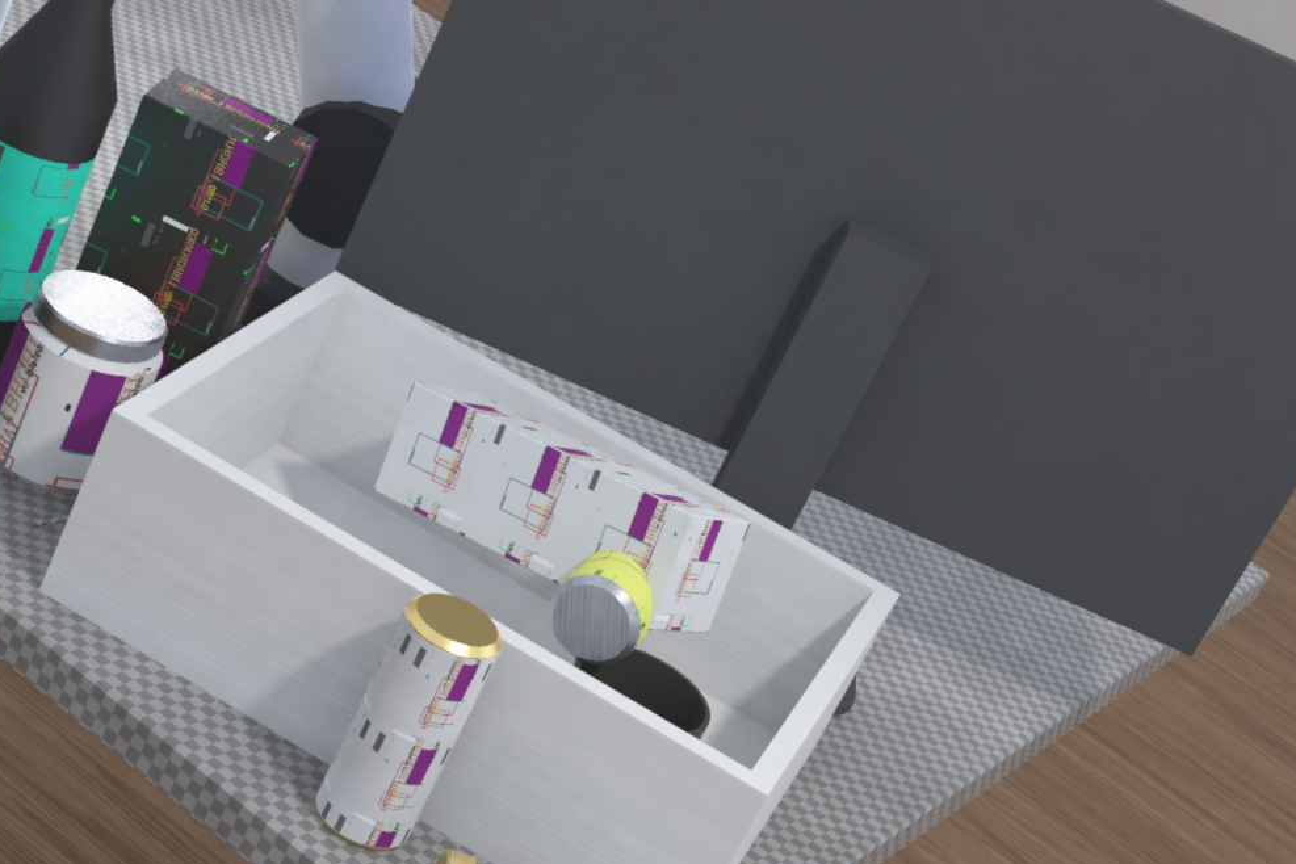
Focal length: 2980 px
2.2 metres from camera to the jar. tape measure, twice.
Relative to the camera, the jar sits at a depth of 2.2 metres.
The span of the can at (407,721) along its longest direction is 0.2 metres.
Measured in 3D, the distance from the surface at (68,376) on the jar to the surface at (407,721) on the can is 0.4 metres.
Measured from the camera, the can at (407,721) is 2 metres away.
